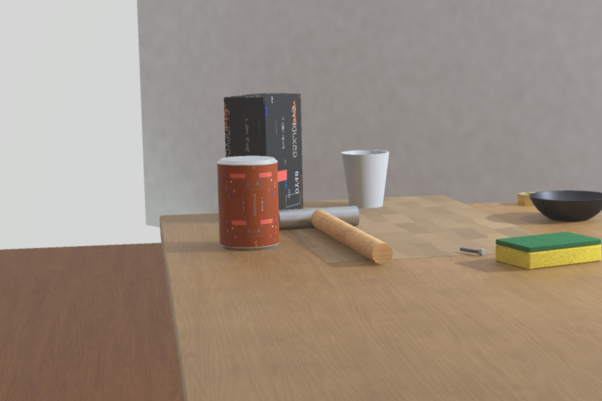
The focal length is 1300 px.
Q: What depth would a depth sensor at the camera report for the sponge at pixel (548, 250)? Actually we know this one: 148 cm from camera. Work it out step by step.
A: Depth = 148.0 cm (your figure)
No estimate is needed, so the answer is 148.0 cm.
